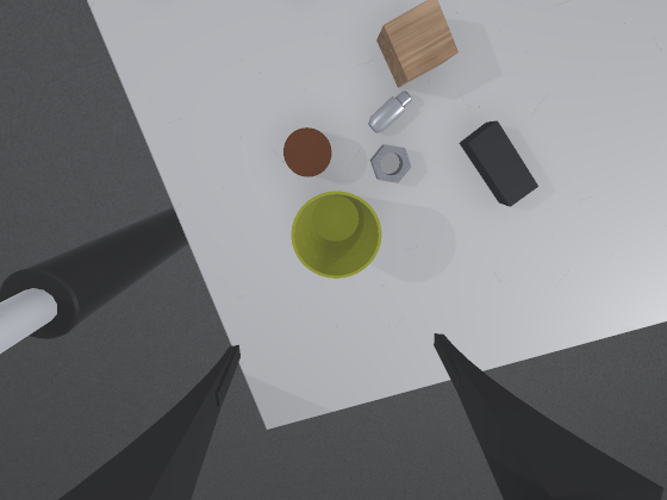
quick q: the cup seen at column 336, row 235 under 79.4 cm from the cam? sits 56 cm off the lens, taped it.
yep
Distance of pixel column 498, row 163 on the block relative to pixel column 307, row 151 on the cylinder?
Straight line: 26.8 cm.
